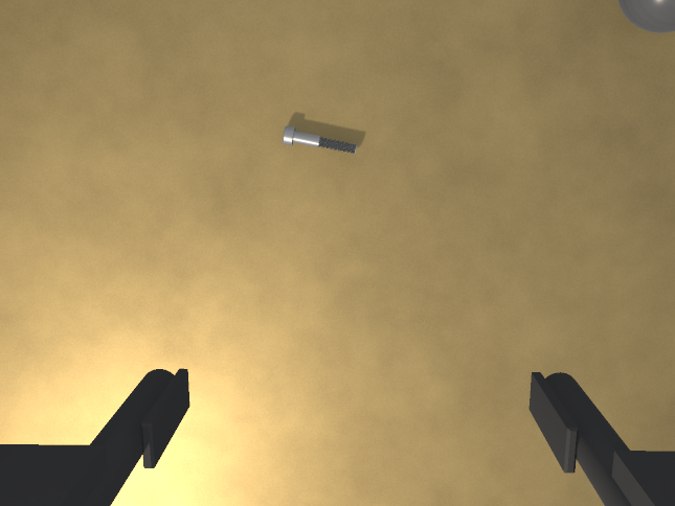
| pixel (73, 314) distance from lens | 35.6 cm |
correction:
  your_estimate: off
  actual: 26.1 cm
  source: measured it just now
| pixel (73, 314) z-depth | 26.1 cm |
